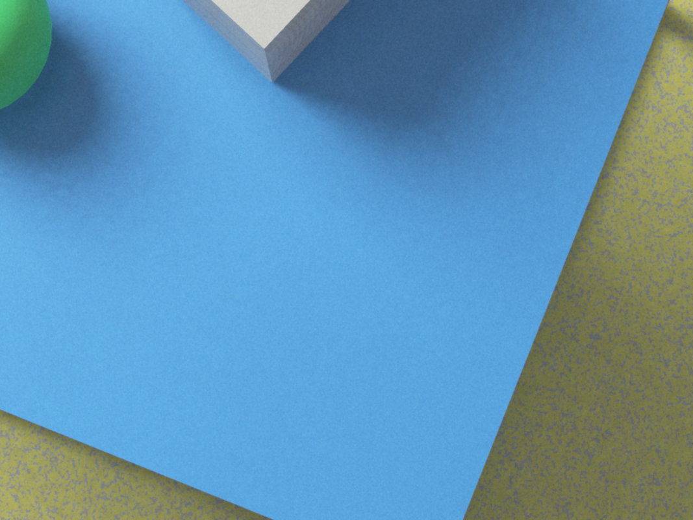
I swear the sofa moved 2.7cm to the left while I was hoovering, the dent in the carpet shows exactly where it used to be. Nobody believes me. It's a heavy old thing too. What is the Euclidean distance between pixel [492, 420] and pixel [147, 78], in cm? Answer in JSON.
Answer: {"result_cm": 19.1}
